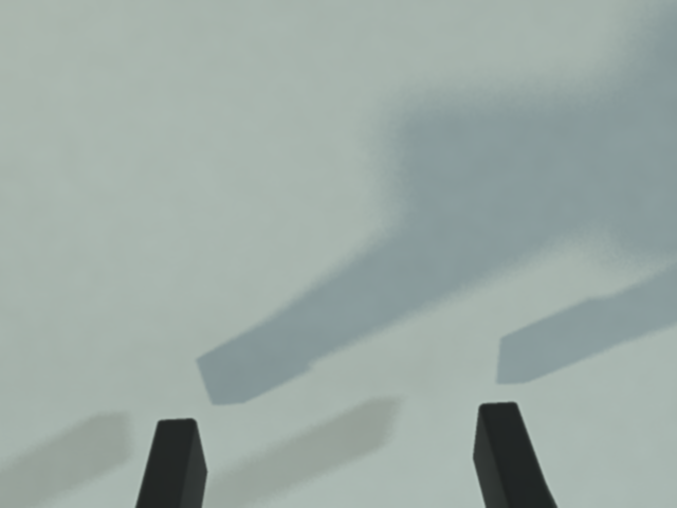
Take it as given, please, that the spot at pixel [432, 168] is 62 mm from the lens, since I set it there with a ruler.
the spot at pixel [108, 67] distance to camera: 53 mm.
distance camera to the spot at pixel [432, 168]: 62 mm.
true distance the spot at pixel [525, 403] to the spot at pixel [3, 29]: 74 mm.
